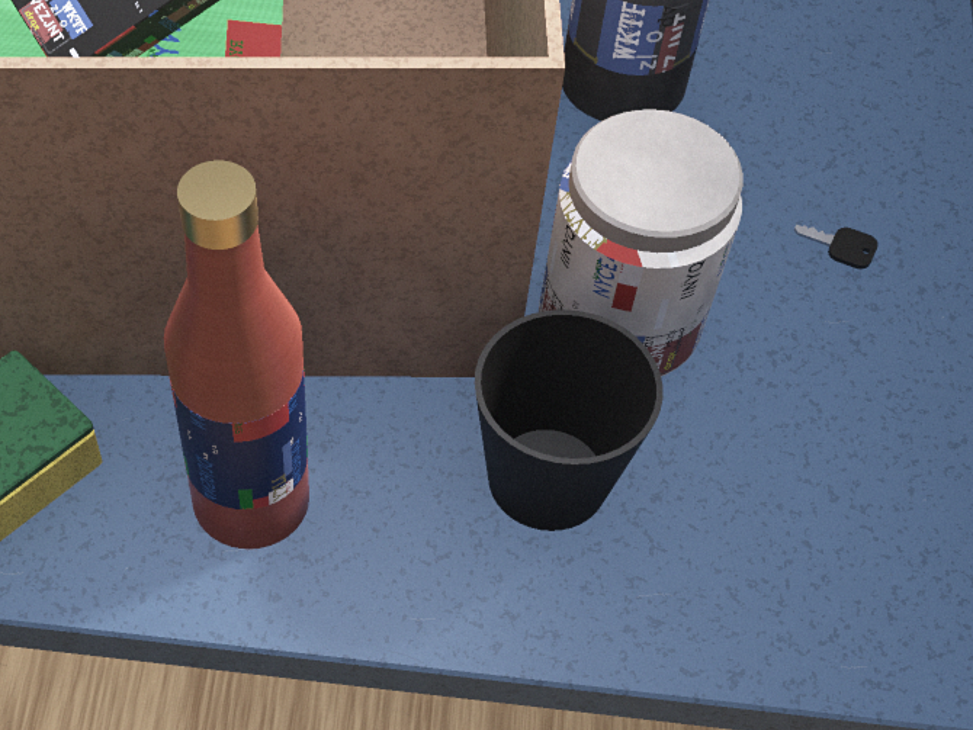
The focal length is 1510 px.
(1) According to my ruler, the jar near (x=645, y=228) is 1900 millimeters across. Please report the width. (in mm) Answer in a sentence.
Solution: Roughly 85 millimeters. The 1900 millimeters figure must have the wrong number or unit.
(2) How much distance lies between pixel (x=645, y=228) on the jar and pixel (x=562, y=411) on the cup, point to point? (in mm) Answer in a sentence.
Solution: It comes to 111 millimeters.
